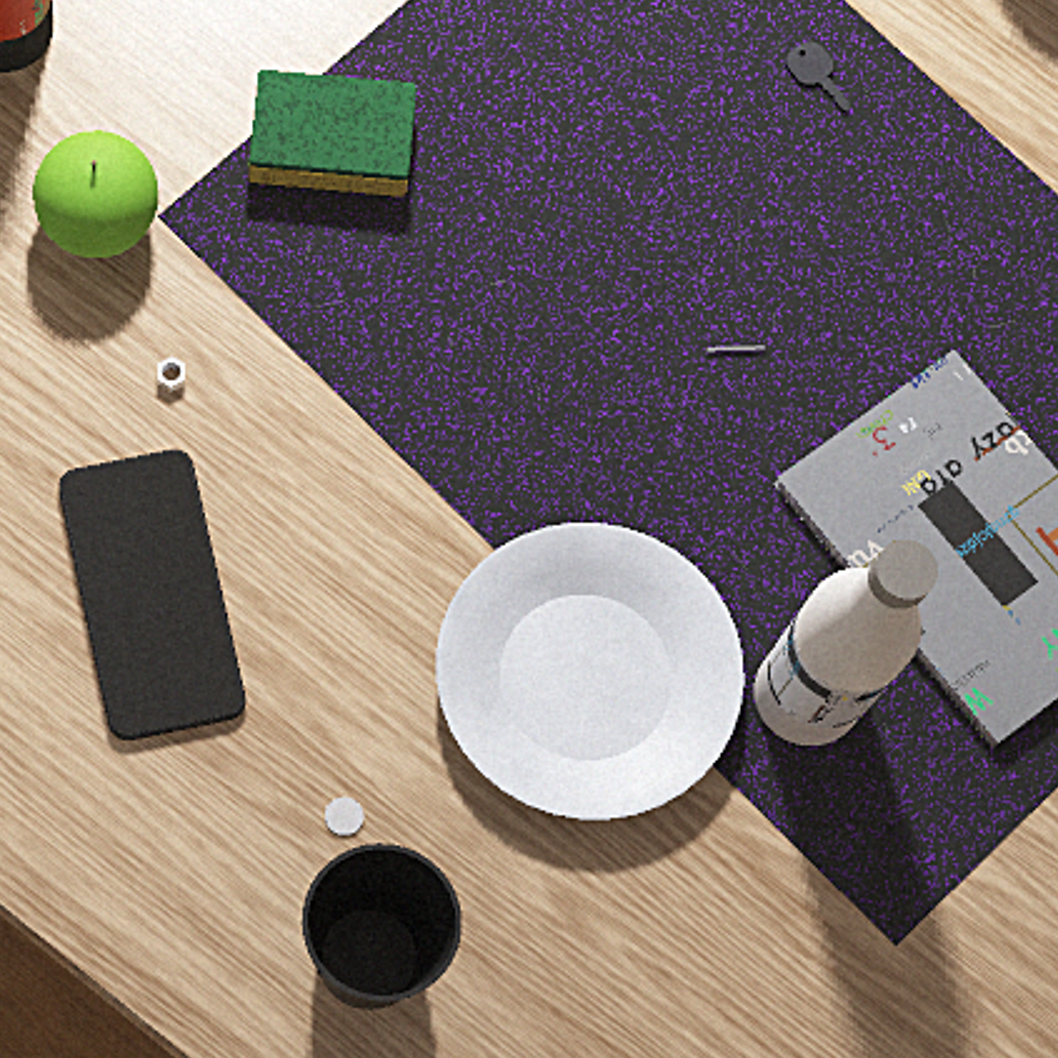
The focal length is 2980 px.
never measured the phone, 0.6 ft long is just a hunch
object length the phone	0.5 ft
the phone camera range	5.5 ft
